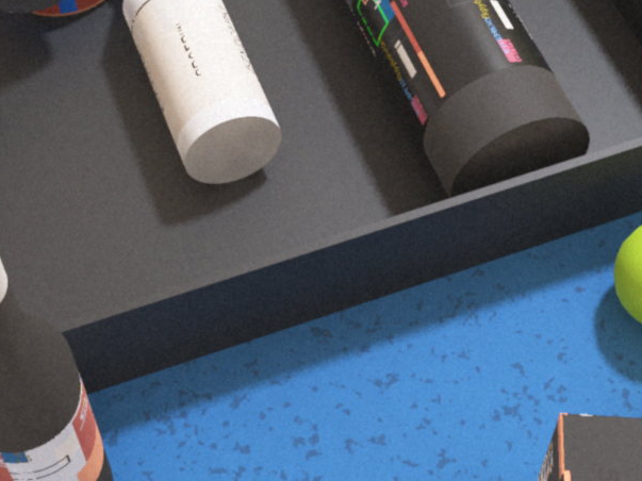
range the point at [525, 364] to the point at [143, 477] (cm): 22
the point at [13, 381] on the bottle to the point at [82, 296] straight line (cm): 21
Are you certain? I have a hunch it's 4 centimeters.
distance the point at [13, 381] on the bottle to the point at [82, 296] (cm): 21
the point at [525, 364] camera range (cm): 77
